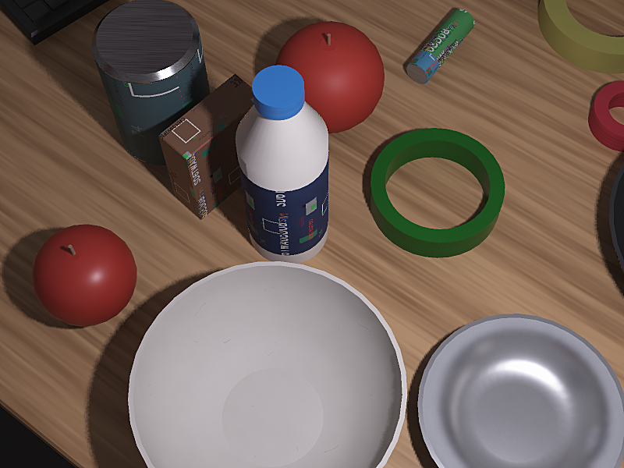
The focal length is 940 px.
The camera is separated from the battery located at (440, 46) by 0.75 metres.
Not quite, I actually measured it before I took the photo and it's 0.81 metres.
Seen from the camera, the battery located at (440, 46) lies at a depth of 0.81 metres.
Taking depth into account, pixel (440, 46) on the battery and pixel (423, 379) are 0.31 metres apart.
